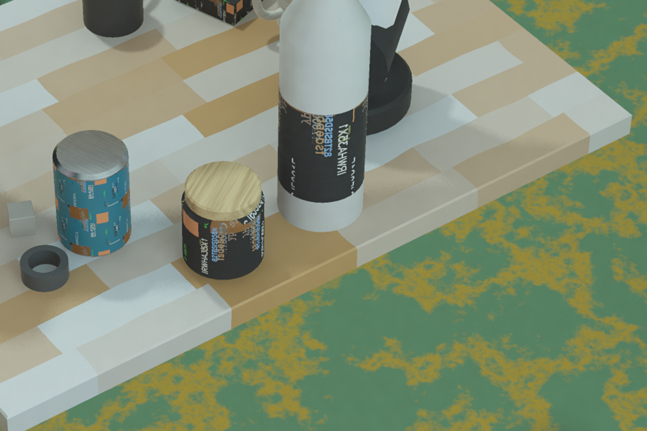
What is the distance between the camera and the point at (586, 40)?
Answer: 4.12 m
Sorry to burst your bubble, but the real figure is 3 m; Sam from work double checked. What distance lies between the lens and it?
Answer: 3 m
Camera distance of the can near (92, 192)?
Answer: 1.73 m
